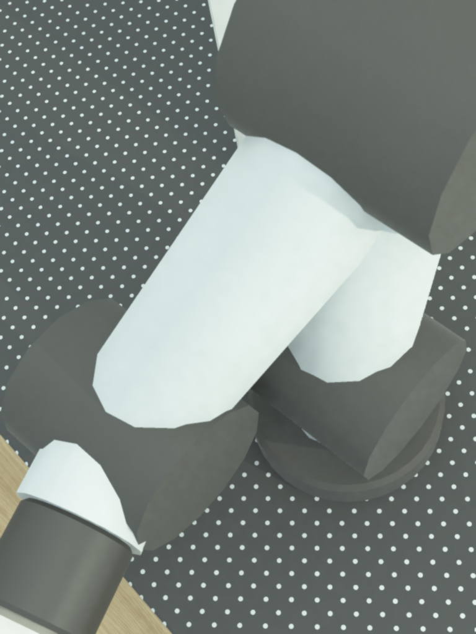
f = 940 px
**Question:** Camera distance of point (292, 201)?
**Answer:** The range from the camera to point (292, 201) is 41.9 centimetres.

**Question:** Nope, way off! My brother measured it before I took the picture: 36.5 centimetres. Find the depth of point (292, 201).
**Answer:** Along the camera's viewing axis, point (292, 201) is 36.5 centimetres out.

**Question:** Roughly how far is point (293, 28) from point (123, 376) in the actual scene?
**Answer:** The straight-line distance between point (293, 28) and point (123, 376) is 19.3 centimetres.

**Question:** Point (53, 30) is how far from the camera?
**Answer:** Relative to the camera, point (53, 30) sits at a depth of 79.2 centimetres.

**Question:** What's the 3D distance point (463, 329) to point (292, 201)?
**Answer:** From point (463, 329) to point (292, 201) it is 30.1 centimetres.

